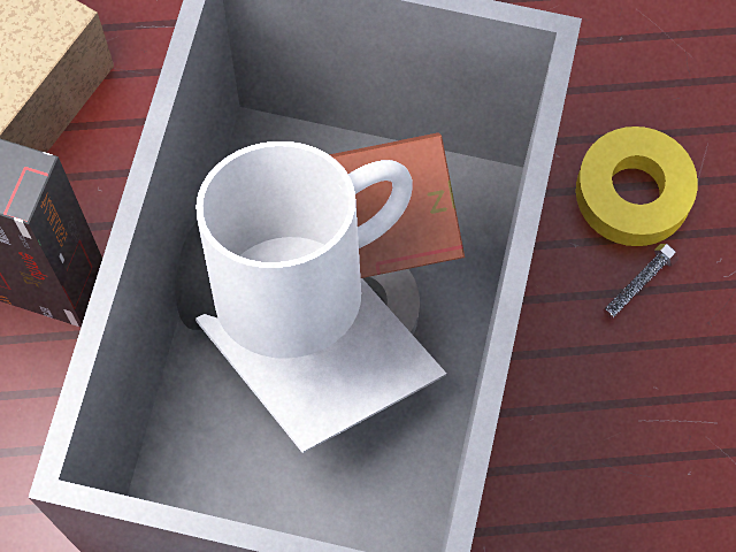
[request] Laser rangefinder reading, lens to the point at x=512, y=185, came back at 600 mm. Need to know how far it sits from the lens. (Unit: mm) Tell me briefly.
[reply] Based on your figure, 600 mm.
